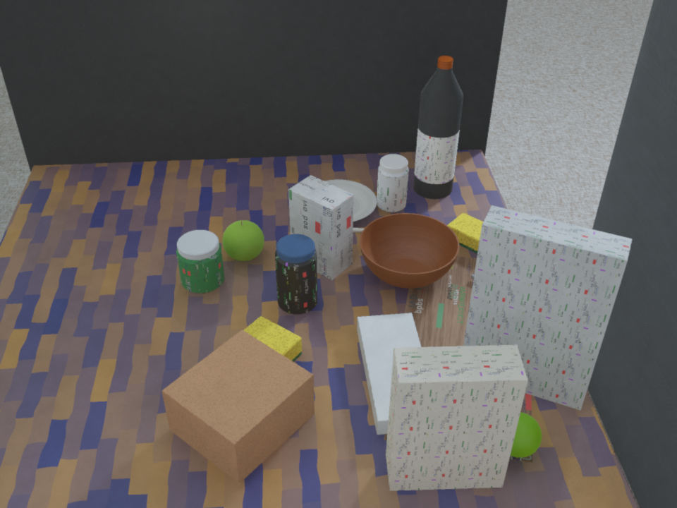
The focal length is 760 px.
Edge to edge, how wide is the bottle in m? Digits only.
0.09
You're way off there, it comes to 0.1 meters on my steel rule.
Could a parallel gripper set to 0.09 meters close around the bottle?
Nope.
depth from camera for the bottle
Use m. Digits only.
1.83
